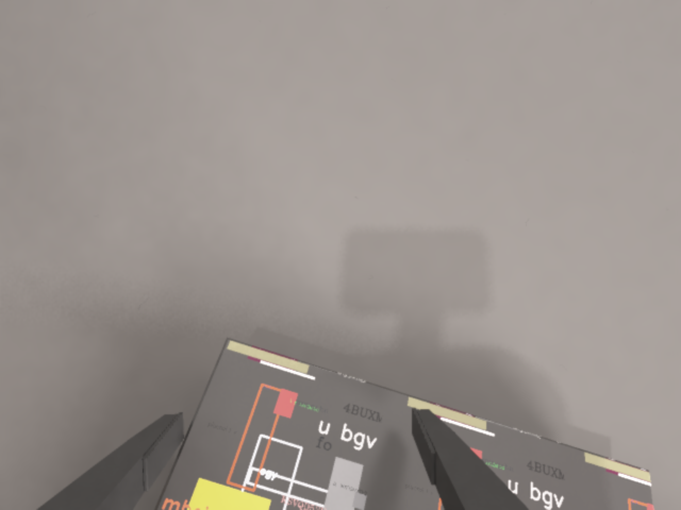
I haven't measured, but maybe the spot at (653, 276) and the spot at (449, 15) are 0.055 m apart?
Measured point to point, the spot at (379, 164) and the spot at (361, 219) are 0.038 m apart.
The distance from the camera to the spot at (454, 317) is 0.208 m.
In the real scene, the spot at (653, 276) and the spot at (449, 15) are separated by 0.216 m, point to point.
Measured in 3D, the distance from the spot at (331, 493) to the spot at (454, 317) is 0.099 m.
